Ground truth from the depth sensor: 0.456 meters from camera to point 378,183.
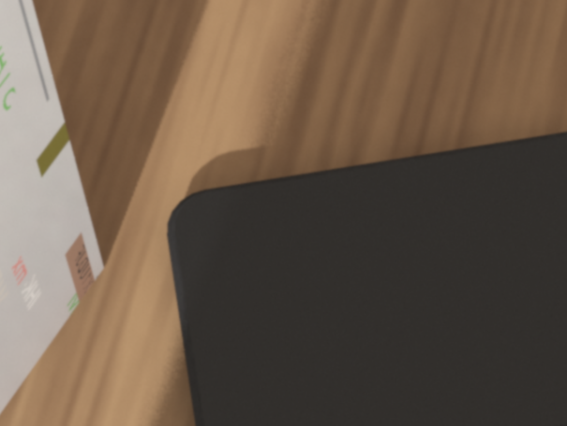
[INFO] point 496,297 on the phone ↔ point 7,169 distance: 0.114 meters
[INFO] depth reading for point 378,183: 0.456 meters
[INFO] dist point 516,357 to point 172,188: 0.086 meters
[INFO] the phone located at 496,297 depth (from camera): 0.443 meters
